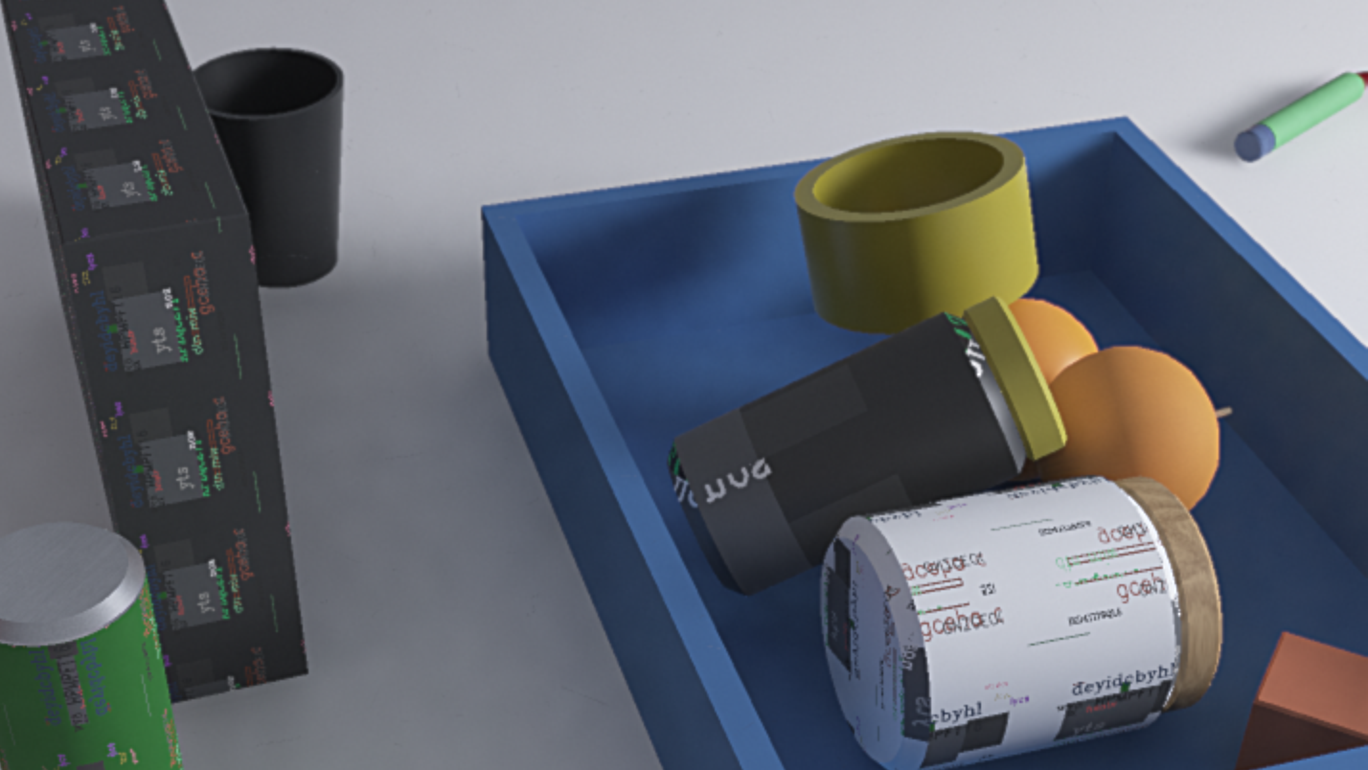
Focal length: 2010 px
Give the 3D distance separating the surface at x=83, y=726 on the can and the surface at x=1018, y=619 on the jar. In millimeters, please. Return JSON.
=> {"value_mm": 289}
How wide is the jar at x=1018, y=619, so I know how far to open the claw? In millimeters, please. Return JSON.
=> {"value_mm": 85}
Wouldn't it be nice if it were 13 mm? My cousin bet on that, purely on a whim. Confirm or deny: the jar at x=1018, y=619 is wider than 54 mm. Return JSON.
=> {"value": true}
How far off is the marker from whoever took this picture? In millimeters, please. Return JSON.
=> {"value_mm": 1042}
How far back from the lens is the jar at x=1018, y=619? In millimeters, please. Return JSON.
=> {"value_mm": 639}
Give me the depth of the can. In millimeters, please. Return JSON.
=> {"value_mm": 577}
